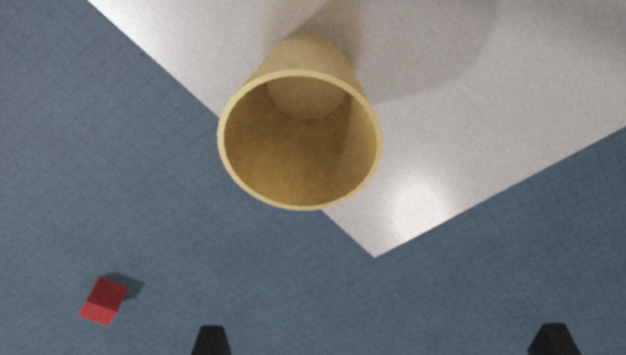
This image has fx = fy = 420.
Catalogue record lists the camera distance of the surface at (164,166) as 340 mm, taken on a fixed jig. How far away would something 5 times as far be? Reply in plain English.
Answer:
That would be 1700 mm.
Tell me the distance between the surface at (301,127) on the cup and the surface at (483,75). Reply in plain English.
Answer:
Straight-line distance, the surface at (301,127) on the cup to the surface at (483,75): 126 mm.
